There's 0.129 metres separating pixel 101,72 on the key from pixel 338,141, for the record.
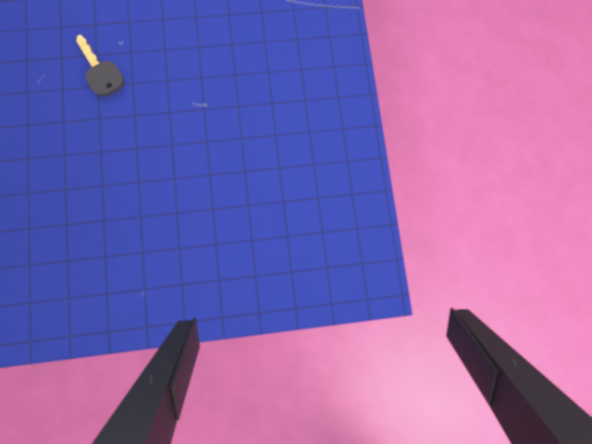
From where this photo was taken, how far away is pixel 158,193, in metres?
0.194 metres
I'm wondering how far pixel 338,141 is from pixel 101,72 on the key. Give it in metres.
0.129 metres
